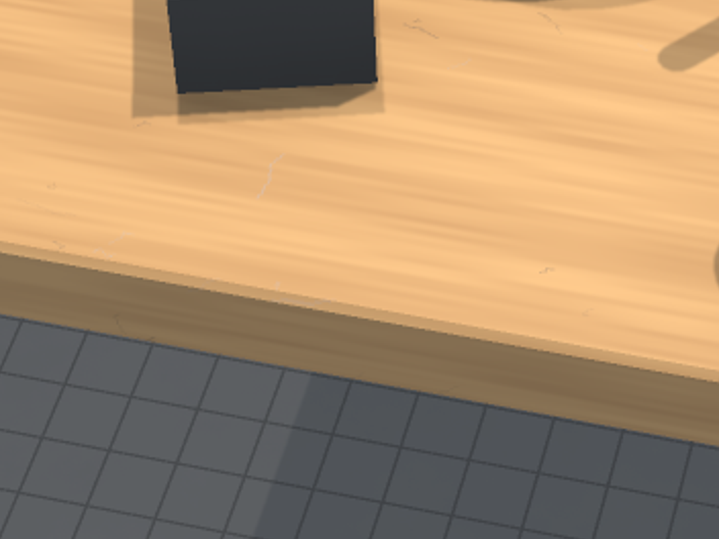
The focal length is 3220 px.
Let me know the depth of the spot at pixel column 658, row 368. 77.7 centimetres
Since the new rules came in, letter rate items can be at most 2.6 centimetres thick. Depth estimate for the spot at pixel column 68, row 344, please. 187.3 centimetres
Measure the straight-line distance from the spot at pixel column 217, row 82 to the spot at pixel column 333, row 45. 3.3 centimetres
